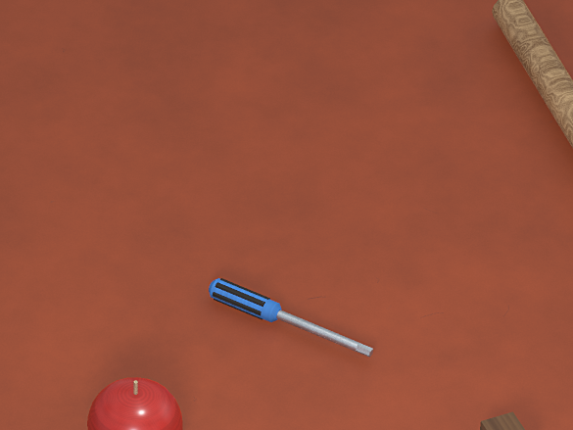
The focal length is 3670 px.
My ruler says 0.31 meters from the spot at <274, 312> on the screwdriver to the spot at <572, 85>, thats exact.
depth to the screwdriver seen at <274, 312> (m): 2.44
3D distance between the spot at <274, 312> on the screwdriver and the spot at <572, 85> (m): 0.31
